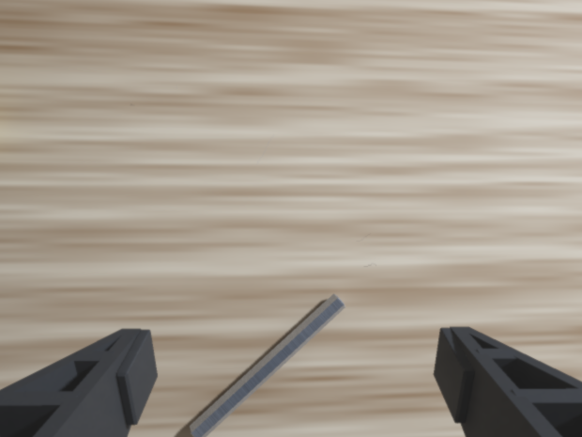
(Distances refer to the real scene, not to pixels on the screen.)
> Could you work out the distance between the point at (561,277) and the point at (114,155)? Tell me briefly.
roughly 8 in
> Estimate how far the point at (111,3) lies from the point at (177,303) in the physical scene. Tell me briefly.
About 5.3 in.
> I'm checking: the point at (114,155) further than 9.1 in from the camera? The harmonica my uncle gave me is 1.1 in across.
no
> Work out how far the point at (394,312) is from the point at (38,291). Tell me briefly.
Around 5.7 in, point to point.
